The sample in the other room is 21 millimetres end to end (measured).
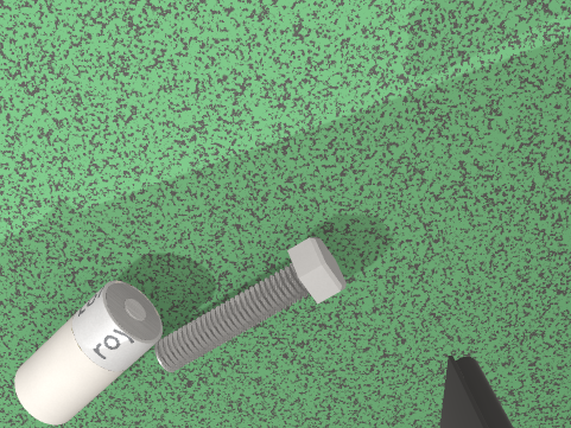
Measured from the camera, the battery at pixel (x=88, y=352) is 250 millimetres away.
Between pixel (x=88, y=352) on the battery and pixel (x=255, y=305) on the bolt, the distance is 71 millimetres.
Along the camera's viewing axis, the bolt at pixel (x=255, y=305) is 259 millimetres out.
